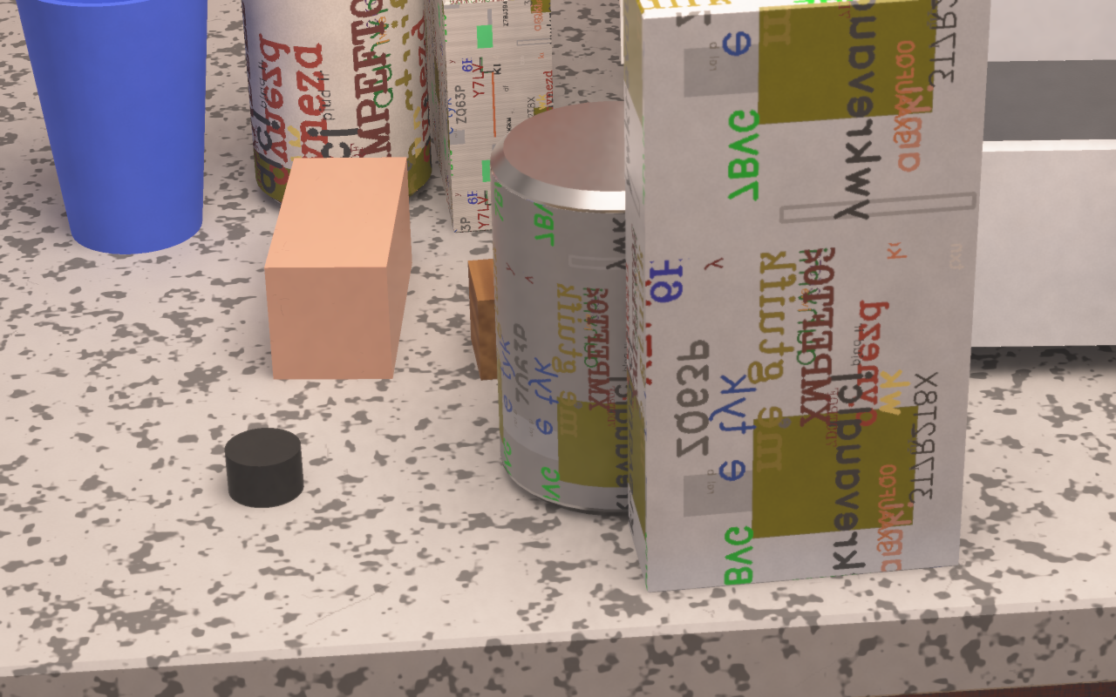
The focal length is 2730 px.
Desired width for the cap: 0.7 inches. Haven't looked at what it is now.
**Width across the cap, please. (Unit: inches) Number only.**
0.9

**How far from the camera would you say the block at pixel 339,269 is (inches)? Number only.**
35.4

